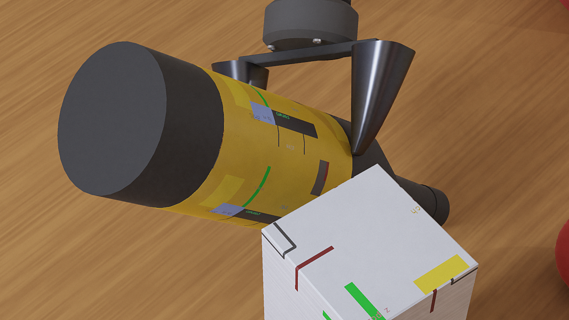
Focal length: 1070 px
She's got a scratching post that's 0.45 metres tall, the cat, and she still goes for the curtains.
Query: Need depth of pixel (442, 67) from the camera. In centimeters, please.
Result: 86.8 cm
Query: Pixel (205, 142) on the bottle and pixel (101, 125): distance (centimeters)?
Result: 5.2 cm
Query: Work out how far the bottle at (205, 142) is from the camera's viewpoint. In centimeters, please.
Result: 51.4 cm
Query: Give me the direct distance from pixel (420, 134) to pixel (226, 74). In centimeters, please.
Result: 21.4 cm
